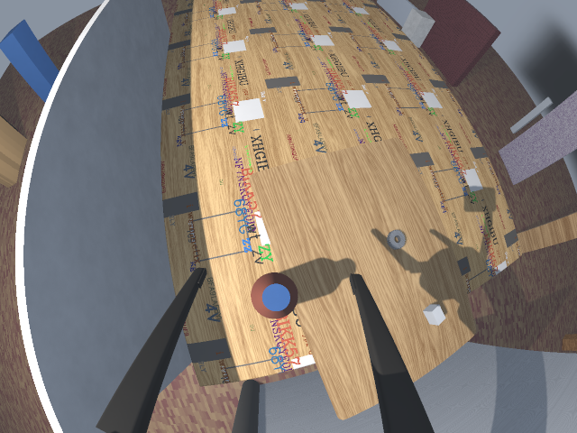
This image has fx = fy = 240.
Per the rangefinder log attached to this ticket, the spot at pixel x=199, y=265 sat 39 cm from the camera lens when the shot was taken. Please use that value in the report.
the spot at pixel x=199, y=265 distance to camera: 39 cm
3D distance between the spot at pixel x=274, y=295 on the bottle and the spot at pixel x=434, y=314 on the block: 33 cm
